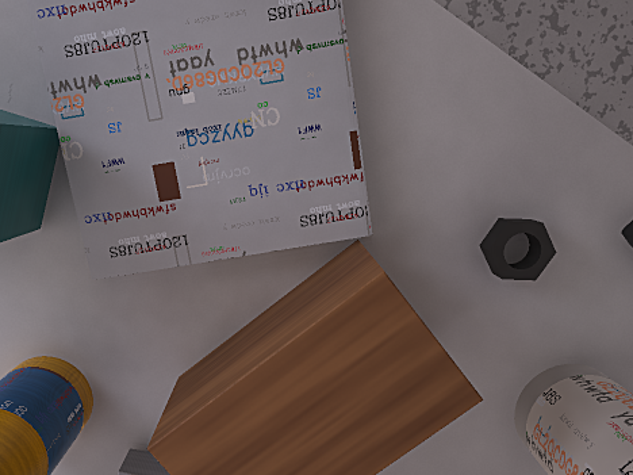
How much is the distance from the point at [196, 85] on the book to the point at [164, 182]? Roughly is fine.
Roughly 4cm.
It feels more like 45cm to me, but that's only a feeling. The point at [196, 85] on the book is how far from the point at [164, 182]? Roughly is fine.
About 4cm.
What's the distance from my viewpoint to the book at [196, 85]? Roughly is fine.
26cm from the camera.
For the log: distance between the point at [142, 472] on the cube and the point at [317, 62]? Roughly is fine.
roughly 20cm
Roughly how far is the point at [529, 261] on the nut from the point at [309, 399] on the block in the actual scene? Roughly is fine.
Around 13cm.
